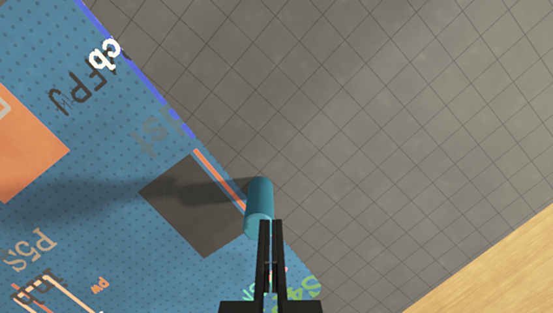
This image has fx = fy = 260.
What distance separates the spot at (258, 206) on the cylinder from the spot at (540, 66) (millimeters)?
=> 252 millimeters.
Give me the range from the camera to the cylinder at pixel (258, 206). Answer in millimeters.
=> 183 millimeters.
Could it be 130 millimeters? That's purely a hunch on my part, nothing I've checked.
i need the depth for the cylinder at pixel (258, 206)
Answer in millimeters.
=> 183 millimeters.
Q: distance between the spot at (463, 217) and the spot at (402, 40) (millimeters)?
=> 180 millimeters.
